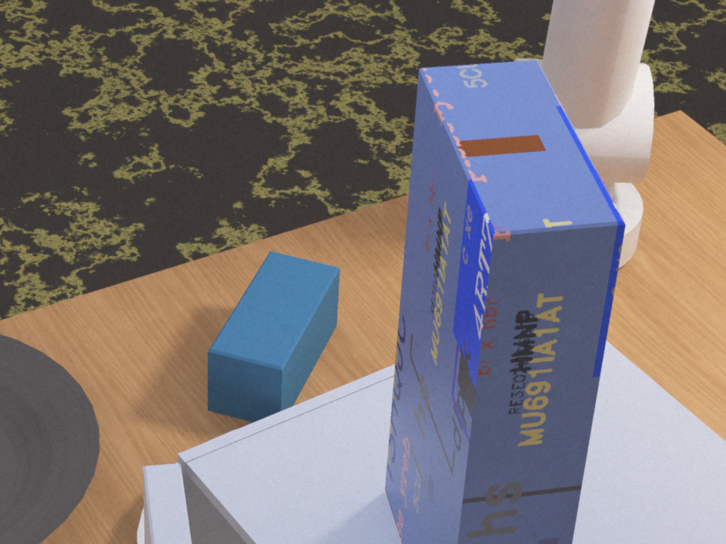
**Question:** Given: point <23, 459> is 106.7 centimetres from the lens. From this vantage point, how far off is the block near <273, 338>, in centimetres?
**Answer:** about 109.6 centimetres

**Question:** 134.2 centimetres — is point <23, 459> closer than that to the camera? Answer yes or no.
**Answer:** yes

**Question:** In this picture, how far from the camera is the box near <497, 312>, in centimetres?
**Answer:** about 54.4 centimetres

